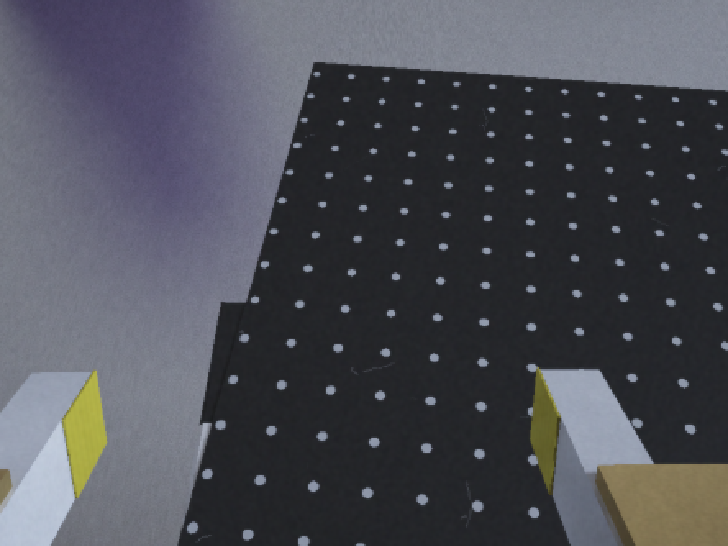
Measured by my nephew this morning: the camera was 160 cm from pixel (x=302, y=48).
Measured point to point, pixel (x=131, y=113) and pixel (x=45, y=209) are 27.3 cm apart.
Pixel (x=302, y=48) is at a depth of 160 cm.
